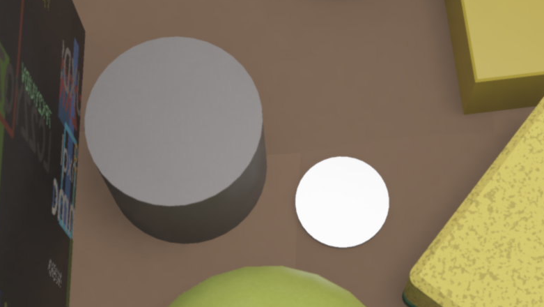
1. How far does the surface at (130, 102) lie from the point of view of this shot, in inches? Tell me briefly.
Close to 11.5 inches.
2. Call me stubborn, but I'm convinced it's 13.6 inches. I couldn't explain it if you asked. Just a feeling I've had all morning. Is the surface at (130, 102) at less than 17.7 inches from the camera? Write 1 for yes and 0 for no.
1
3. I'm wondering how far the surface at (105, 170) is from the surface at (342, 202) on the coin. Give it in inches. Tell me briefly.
About 2.5 inches, straight-line.
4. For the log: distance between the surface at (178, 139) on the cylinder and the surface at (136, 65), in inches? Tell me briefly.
Straight line: 0.8 inches.
